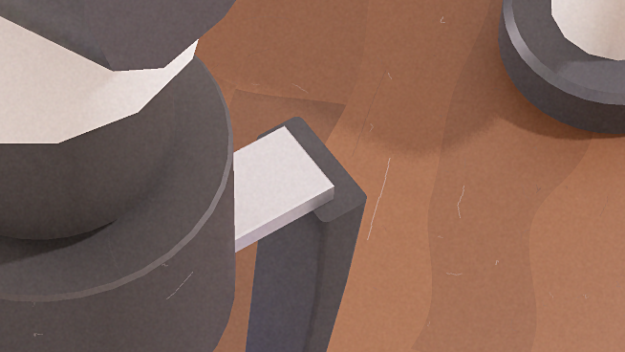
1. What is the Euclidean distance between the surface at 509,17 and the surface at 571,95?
52 millimeters.
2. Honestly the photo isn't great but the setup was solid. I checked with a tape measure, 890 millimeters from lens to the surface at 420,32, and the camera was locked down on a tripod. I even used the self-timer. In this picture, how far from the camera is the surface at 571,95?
840 millimeters.
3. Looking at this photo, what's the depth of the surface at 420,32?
890 millimeters.
